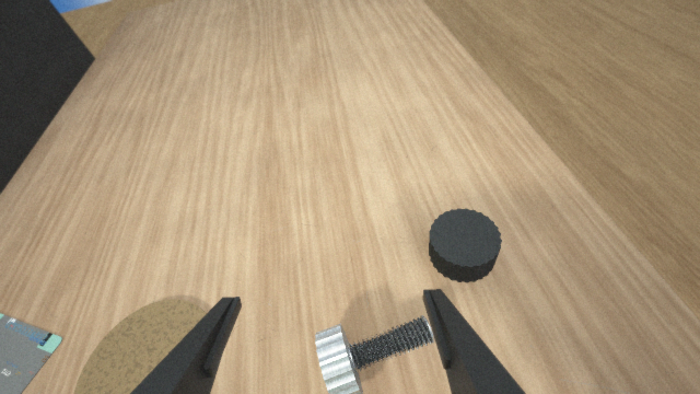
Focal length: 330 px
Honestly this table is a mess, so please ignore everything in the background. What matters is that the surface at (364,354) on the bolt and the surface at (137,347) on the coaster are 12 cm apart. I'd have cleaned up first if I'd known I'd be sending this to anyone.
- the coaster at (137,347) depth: 16.8 cm.
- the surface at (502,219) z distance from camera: 18.4 cm.
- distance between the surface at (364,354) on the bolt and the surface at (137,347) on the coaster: 12 cm.
